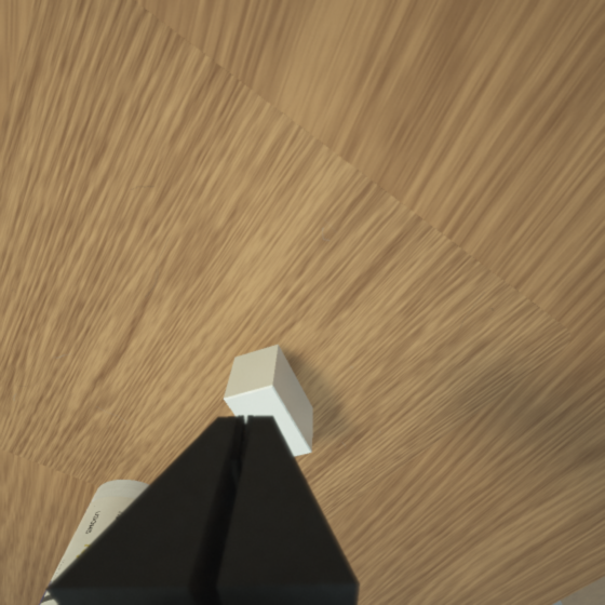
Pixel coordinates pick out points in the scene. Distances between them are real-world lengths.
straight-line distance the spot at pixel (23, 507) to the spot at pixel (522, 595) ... 51 centimetres
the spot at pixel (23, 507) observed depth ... 36.1 centimetres
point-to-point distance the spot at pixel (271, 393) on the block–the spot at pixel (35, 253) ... 15.5 centimetres
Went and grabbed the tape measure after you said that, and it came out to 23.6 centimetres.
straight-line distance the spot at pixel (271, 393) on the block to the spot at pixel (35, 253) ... 23.6 centimetres
